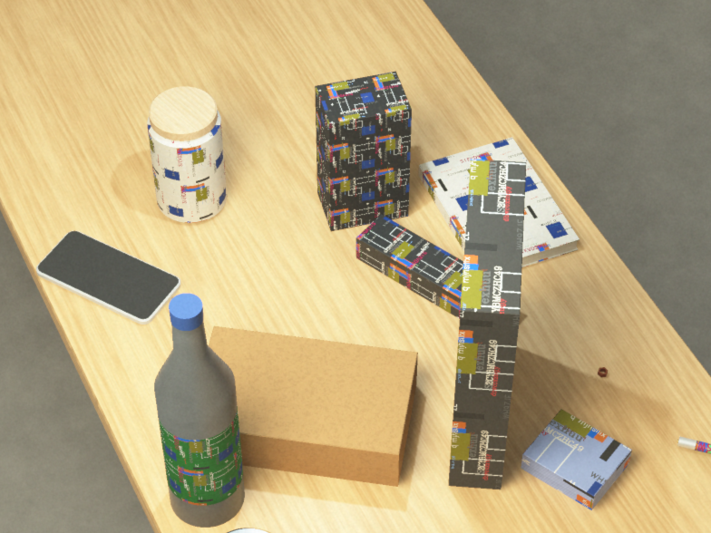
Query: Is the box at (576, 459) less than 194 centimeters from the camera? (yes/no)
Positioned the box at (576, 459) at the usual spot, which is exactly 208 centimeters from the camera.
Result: No
